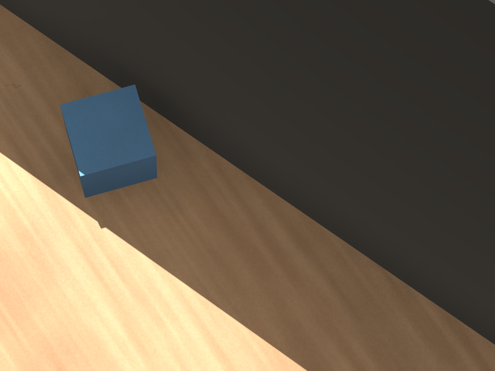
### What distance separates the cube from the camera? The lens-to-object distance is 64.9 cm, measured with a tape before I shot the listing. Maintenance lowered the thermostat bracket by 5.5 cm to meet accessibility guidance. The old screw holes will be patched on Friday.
64.9 cm.

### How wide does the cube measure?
Roughly 3.7 cm.

